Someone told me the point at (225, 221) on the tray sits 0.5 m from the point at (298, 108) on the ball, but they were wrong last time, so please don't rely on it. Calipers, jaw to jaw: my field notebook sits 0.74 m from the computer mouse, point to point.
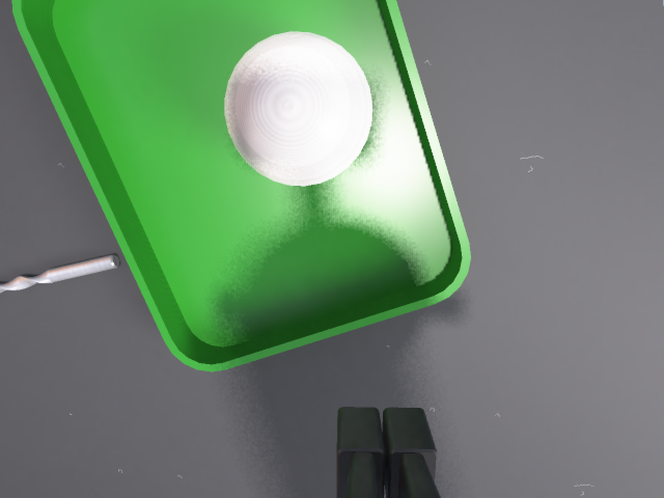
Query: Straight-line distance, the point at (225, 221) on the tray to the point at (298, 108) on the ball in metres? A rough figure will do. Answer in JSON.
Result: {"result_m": 0.09}
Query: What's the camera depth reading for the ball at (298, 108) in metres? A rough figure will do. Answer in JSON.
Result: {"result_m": 0.15}
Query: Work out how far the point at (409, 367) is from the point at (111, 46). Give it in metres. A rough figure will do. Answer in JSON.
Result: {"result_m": 0.21}
